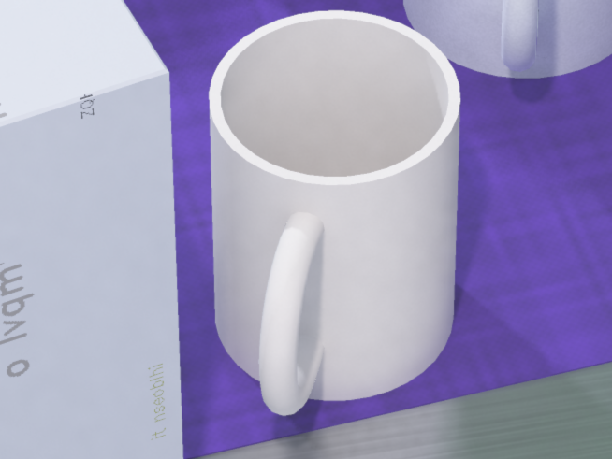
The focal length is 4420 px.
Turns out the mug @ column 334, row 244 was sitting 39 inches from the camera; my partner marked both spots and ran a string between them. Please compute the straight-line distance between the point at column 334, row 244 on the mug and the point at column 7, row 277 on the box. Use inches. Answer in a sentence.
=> I get 4 inches.
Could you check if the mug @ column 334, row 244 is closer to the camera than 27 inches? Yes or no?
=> no
